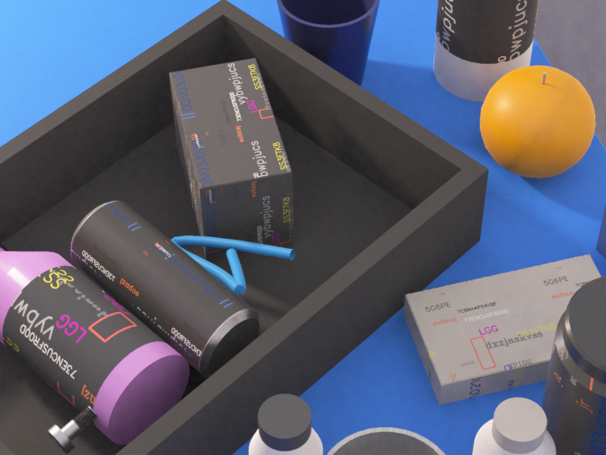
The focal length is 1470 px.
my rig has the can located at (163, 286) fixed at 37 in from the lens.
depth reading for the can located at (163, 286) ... 37 in
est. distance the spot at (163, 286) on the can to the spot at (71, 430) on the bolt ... 4 in
